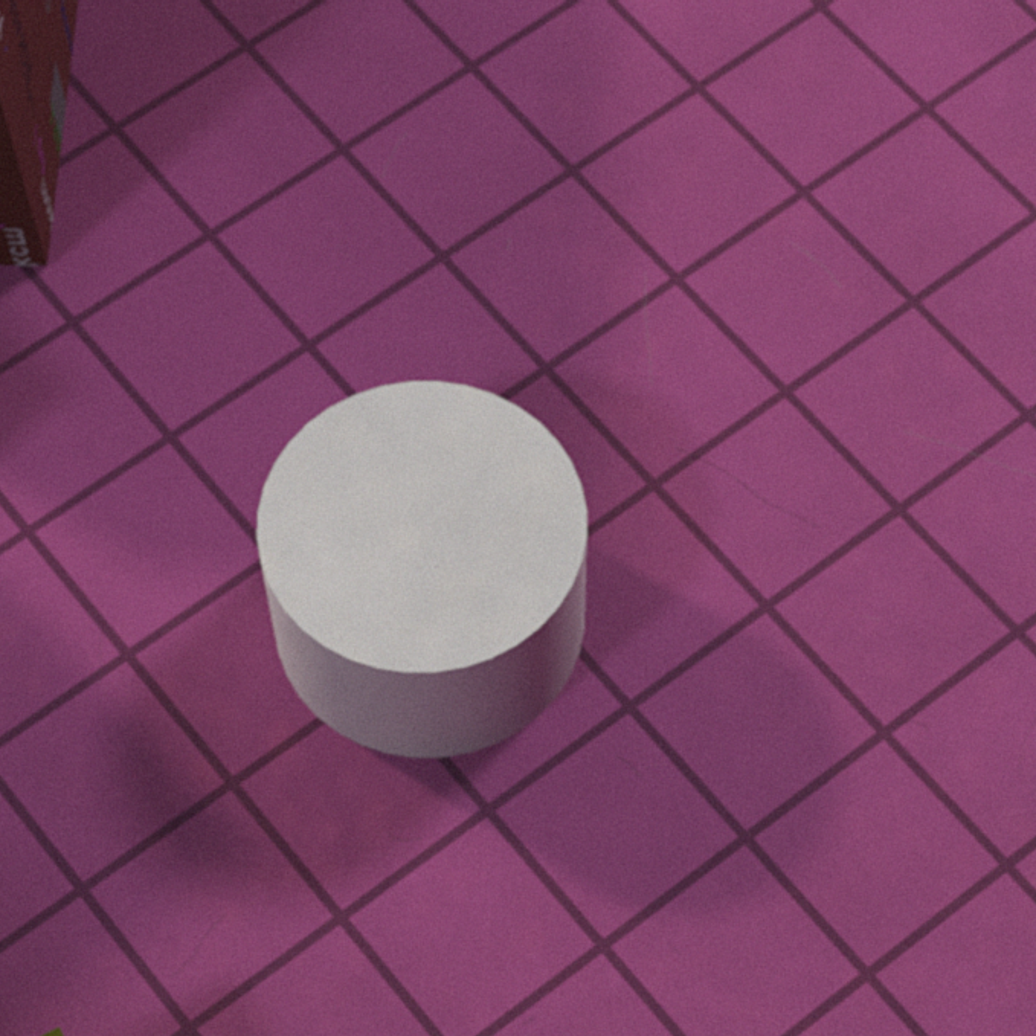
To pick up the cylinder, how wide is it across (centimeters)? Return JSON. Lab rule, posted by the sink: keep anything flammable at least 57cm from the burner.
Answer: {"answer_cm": 4.5}
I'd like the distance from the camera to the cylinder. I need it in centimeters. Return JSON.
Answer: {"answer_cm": 39.9}
